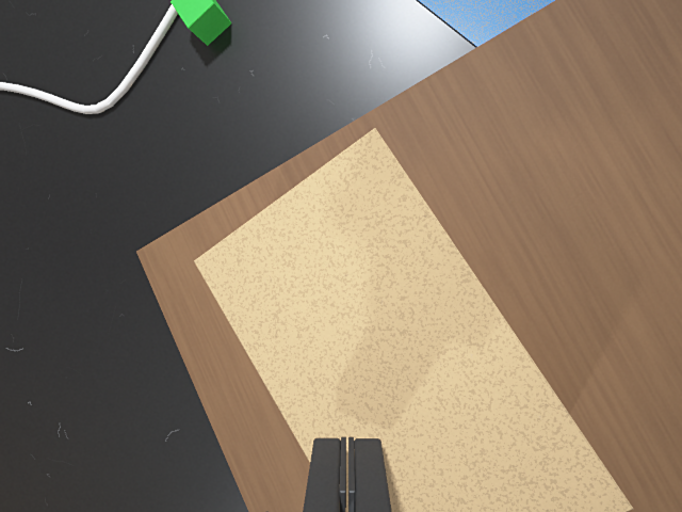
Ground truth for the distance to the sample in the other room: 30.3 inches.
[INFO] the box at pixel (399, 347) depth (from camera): 6.8 inches
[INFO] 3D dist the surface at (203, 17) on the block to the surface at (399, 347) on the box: 9.9 inches
